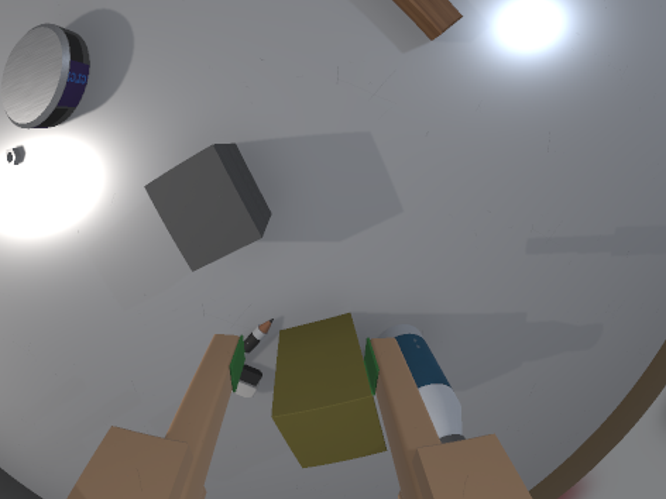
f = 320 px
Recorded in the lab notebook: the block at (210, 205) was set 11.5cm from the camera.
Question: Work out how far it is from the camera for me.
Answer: 11.5cm

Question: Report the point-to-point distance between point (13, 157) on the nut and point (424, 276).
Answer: 27.4cm

